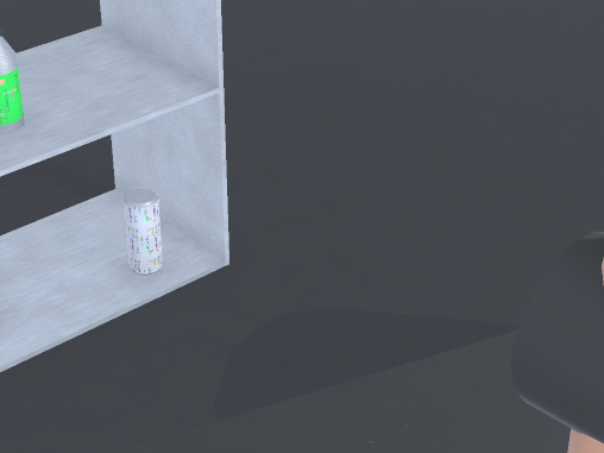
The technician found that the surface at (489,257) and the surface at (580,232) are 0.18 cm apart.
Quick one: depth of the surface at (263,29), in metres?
approximately 3.01 m
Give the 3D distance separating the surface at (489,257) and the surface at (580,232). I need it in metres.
0.18 cm can't be right. It looks like about 0.18 m.
